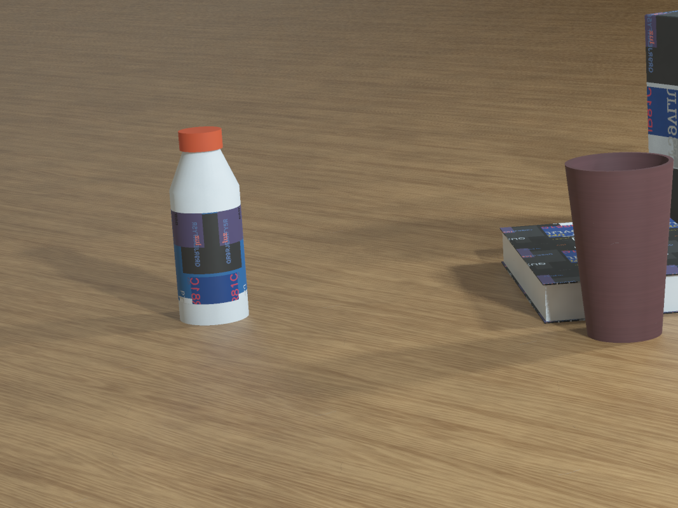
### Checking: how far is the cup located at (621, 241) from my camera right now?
1.23 m.

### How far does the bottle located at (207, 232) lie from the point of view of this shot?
1.35 m.

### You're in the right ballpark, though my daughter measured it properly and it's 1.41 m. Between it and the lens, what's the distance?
1.41 m.

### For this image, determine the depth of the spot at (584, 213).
1.29 m.

